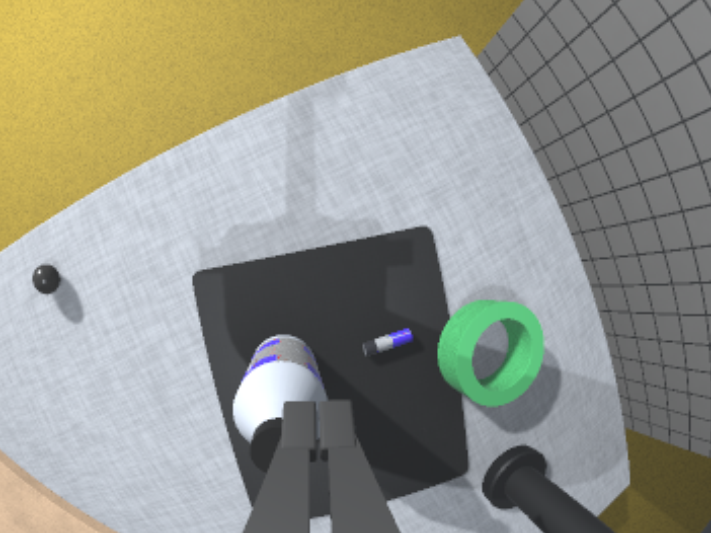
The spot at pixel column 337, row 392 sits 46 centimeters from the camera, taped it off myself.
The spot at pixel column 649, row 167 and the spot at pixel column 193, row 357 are 75.9 centimeters apart.
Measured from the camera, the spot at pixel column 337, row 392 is 46 centimeters away.
